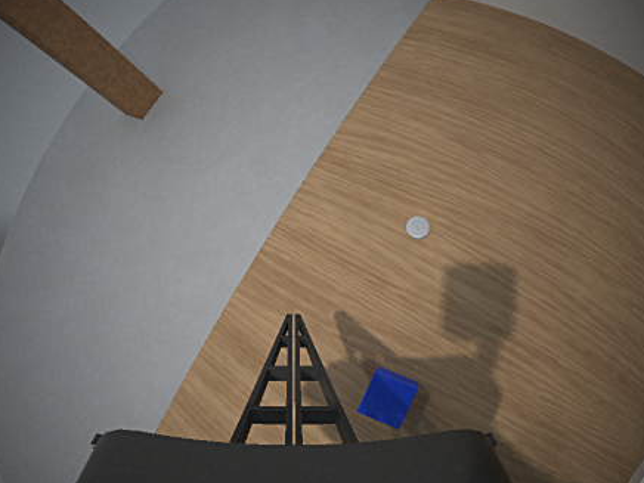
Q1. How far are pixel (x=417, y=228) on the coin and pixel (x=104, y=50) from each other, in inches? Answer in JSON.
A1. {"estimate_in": 92.6}

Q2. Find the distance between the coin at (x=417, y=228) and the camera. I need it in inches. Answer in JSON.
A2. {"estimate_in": 10.3}

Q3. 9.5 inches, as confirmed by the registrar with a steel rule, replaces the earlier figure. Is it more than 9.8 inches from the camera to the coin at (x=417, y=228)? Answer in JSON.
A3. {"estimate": false}

